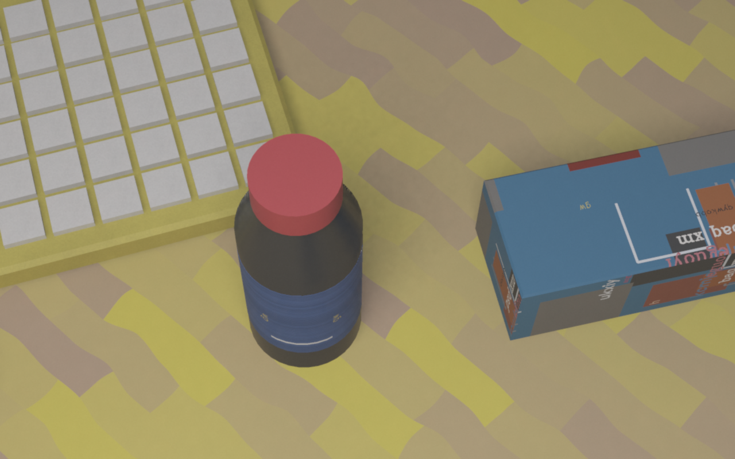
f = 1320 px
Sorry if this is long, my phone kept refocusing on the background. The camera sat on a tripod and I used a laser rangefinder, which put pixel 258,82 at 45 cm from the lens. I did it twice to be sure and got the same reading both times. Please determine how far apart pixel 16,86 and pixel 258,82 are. 8.2 cm
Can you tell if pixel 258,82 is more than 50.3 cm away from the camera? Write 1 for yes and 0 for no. 0
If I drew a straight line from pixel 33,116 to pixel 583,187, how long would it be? 18.3 cm
